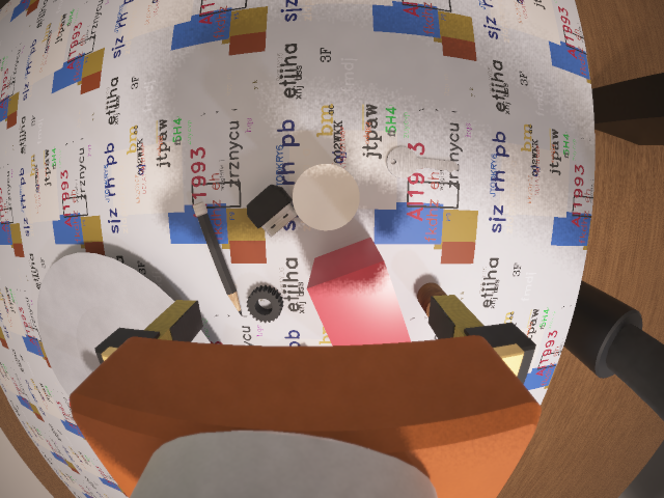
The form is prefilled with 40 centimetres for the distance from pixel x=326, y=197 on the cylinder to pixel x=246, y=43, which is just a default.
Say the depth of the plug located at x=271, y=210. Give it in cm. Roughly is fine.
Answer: 20 centimetres
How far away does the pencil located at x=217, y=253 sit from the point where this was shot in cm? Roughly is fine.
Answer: 21 centimetres
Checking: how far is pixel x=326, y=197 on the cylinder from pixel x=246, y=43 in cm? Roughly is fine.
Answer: 15 centimetres
